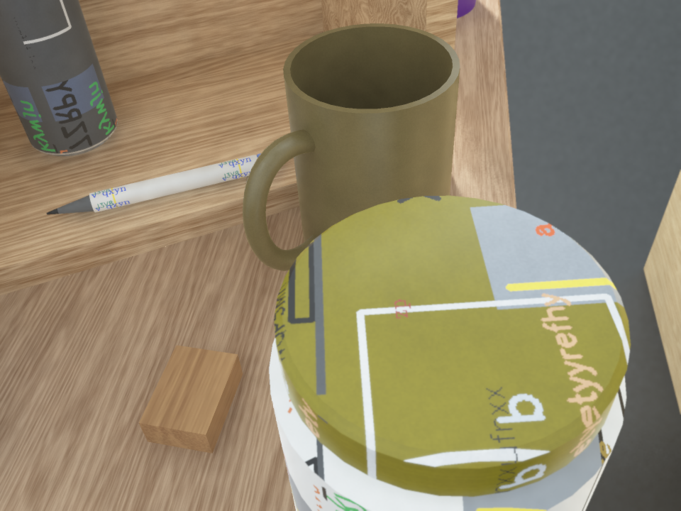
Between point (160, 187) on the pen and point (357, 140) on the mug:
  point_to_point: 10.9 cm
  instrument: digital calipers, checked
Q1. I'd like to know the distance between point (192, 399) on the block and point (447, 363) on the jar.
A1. 13.4 cm.

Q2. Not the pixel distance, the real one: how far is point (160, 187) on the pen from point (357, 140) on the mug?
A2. 10.9 cm.

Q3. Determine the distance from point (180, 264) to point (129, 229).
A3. 2.5 cm.

